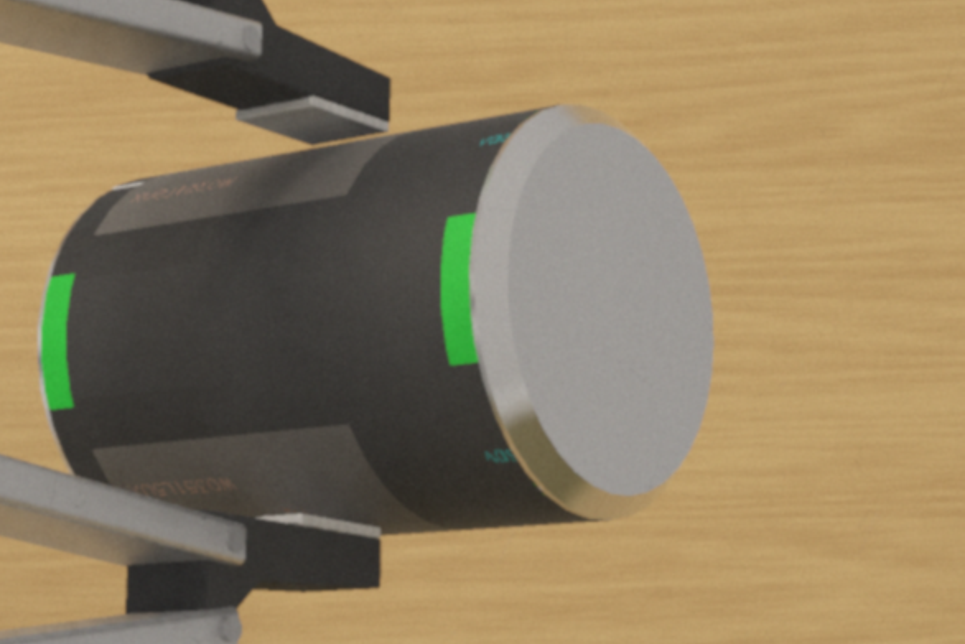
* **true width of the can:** 7.2 centimeters
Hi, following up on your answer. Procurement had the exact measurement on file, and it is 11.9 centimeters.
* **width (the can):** 11.9 centimeters
